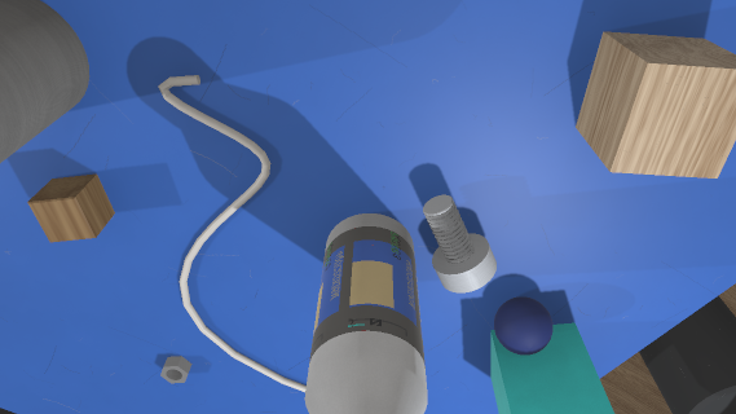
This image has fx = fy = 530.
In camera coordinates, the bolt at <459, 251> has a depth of 32.3 cm.
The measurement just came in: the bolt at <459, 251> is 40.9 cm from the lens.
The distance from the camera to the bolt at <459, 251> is 40.9 cm.
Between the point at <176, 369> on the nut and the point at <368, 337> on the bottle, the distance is 28.6 cm.
